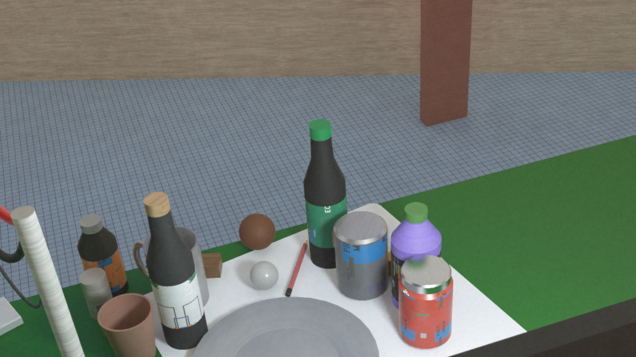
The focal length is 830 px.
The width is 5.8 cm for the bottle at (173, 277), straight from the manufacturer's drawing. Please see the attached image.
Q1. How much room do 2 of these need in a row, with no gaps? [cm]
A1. 11.6 cm.

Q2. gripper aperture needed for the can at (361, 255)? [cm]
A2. 7.2 cm.

